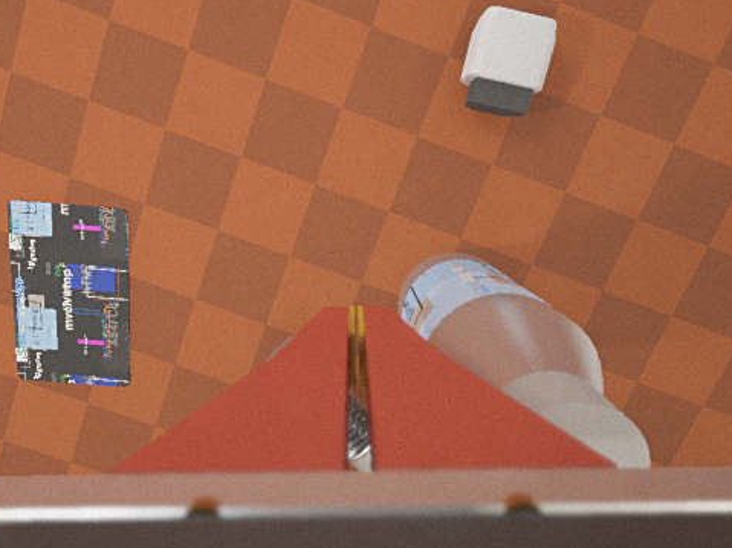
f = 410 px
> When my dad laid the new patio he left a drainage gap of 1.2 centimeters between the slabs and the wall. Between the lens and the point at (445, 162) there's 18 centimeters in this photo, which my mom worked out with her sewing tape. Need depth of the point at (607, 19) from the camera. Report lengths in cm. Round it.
Roughly 17 centimeters
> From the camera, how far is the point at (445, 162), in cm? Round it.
18 centimeters
